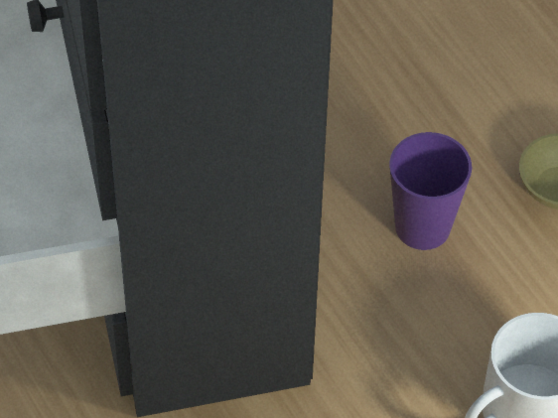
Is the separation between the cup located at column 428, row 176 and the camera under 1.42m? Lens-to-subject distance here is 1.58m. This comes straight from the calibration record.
No.
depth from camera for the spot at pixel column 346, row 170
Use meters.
The depth of the spot at pixel column 346, row 170 is 1.63m.
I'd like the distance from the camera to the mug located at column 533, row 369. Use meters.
The mug located at column 533, row 369 is at a depth of 1.52m.
